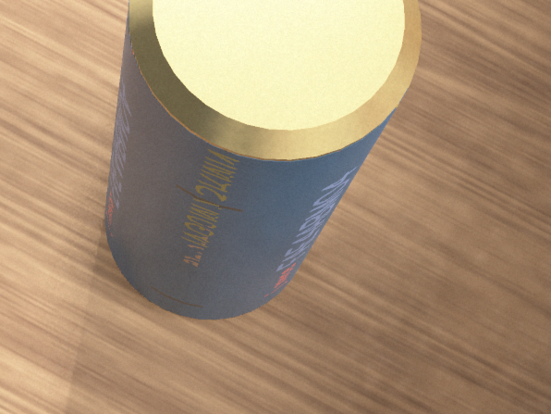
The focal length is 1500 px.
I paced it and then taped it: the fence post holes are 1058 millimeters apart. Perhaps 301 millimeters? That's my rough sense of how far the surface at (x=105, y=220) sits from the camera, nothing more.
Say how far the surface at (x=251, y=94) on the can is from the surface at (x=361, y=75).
~20 millimeters
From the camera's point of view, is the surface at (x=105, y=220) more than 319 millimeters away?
yes
